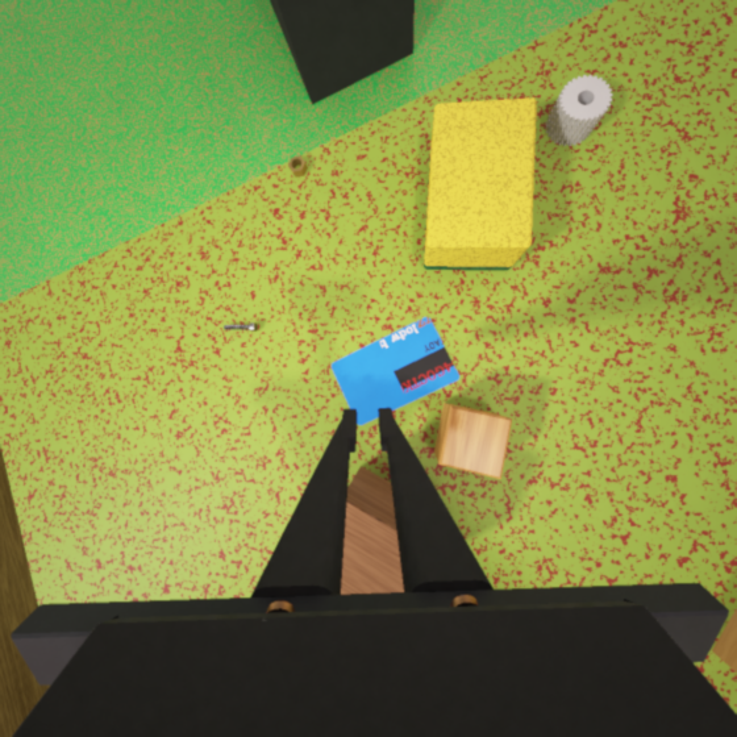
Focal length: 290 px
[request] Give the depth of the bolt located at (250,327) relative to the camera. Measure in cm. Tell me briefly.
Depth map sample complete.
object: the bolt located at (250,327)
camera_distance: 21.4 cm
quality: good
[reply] From what you told me, 21.4 cm.
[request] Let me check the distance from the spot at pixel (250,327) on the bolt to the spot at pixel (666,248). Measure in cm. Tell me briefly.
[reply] Straight line: 28.3 cm.
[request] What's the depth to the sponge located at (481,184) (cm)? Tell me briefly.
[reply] 16.9 cm from the camera.
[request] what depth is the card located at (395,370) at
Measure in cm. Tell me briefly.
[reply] Depth: 20.4 cm.
